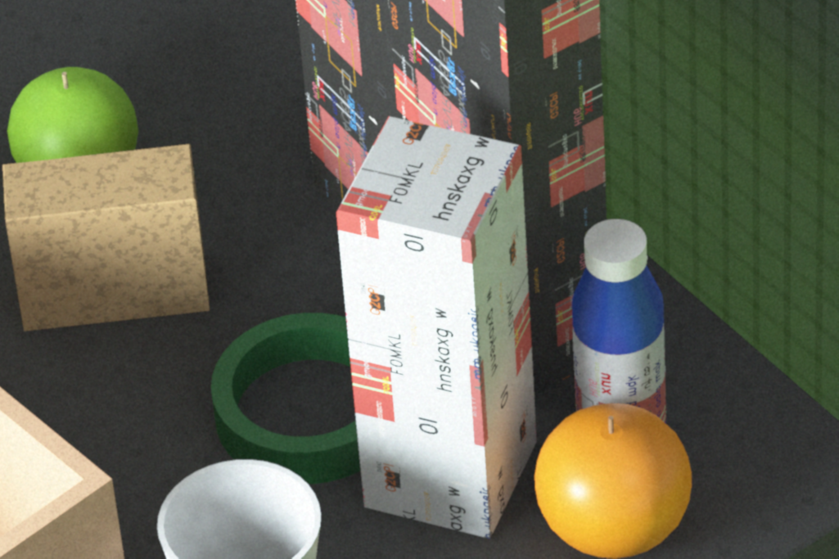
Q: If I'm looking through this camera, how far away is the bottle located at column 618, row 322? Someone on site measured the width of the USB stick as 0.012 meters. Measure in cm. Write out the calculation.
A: Physical size ≈ 4.4 cm
Endpoints: (572, 323), (663, 321)
Apparent size = √((663 - 572)² + (323 - 321)²) = 91 px
Focal length ≈ 4480 px
Depth = focal length · physical size / apparent size = 4480 · 4.4 / 91 = 216.6 cm
